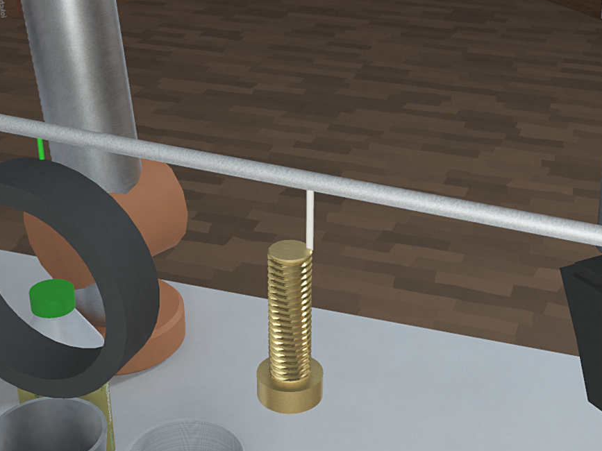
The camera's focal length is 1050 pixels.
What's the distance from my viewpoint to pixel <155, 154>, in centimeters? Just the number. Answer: 37.2
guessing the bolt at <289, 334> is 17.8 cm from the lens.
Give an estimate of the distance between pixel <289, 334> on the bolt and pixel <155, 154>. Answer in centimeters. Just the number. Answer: 7.9
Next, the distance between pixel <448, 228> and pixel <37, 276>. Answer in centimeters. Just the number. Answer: 154.8
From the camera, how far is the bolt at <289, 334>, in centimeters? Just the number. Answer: 37.2
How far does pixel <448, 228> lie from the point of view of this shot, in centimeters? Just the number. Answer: 245.8
